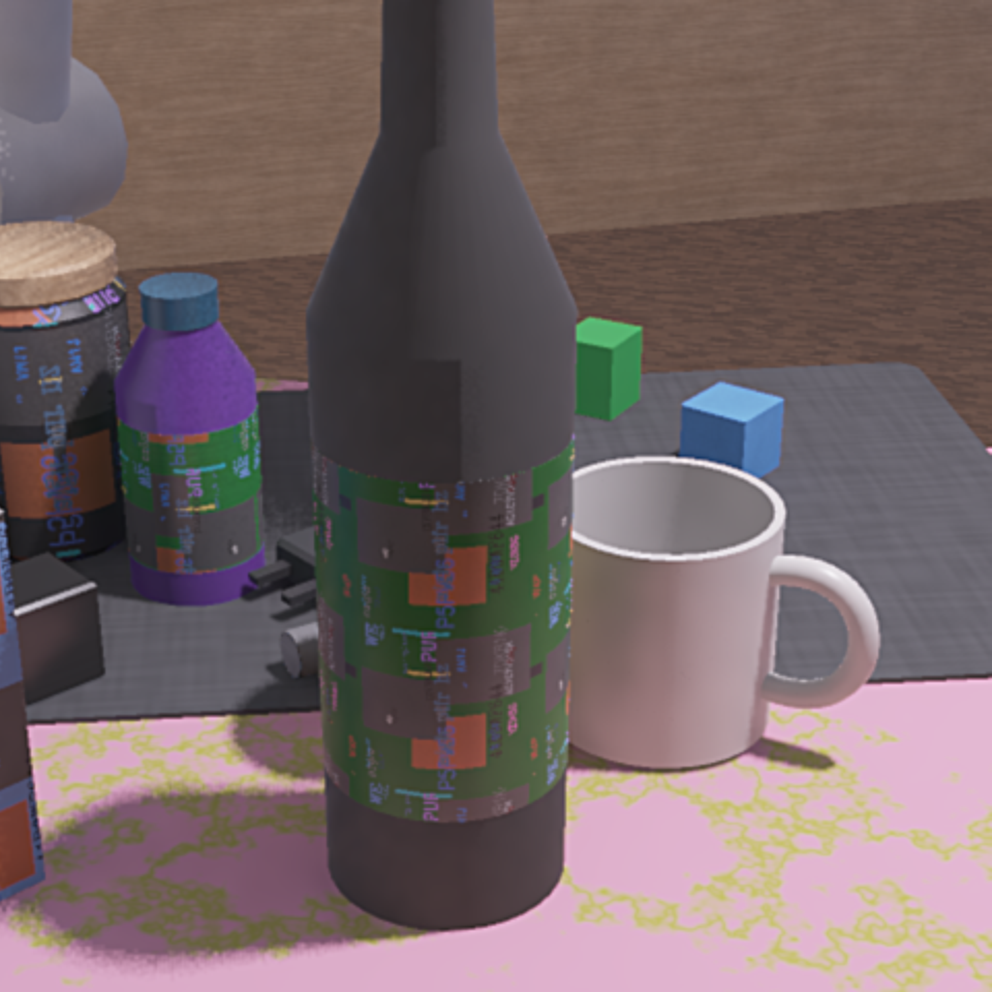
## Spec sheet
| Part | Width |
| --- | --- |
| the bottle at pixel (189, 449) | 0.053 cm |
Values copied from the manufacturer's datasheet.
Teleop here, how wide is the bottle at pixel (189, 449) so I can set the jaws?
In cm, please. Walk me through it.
0.053 cm can't be right, so I'll go by the picture.
Depth ≈ 76.3 cm
Endpoints: (120, 444), (256, 435)
Size in pixels = √((256 - 120)² + (444 - 435)²) = 136 px
Focal length ≈ 1960 px
True size = depth · size in pixels / focal length = 76.3 · 136 / 1960 = 5.3 cm
